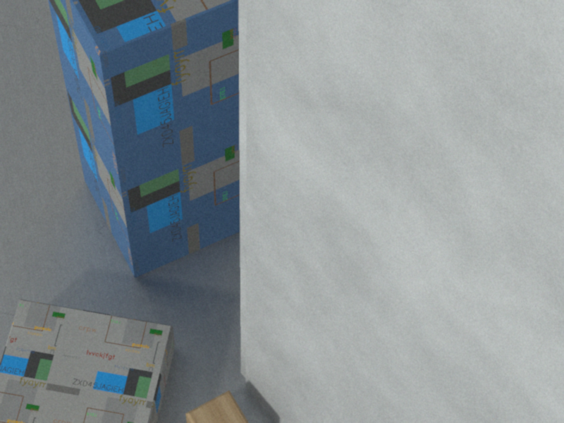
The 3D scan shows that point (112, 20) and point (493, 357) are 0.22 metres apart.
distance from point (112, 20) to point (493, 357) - 0.22 metres
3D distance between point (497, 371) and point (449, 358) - 0.028 metres
